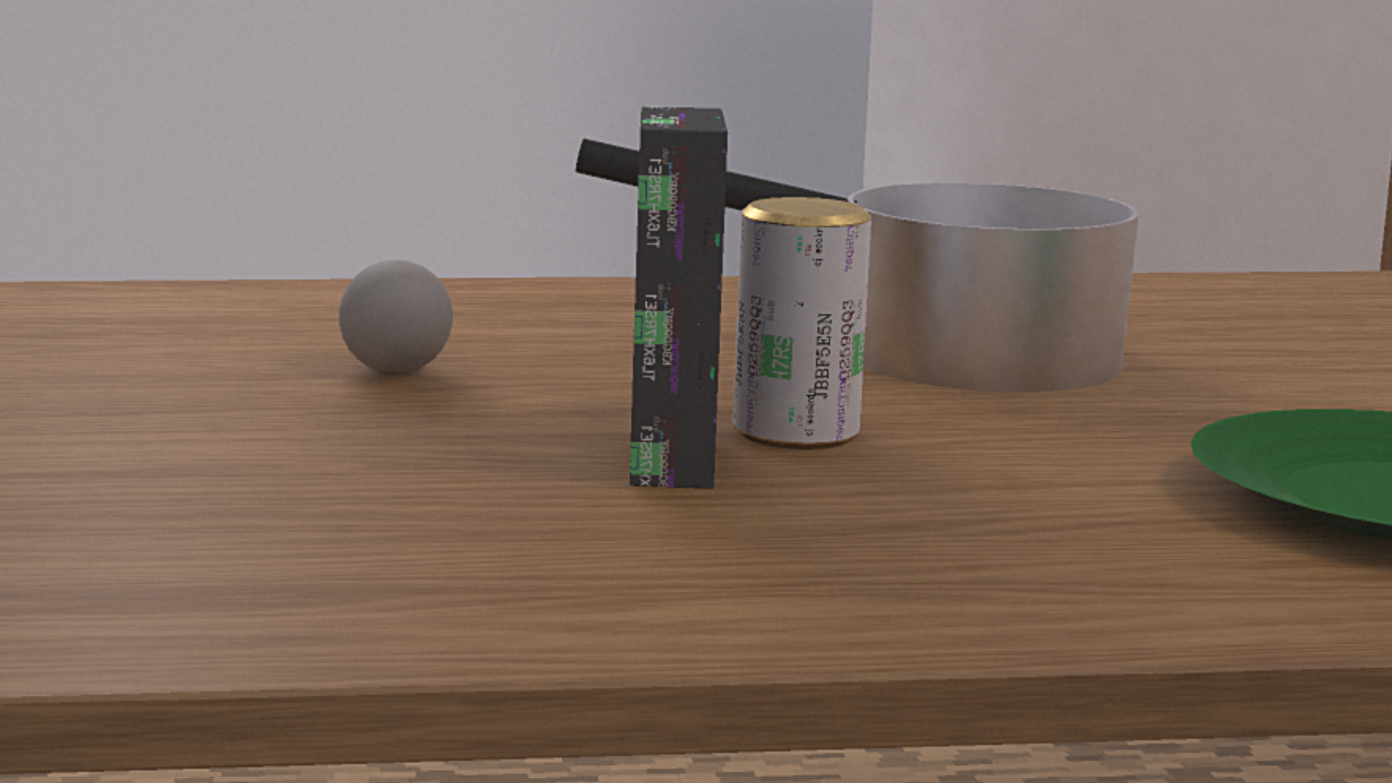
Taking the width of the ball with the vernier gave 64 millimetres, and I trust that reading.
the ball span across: 64 millimetres
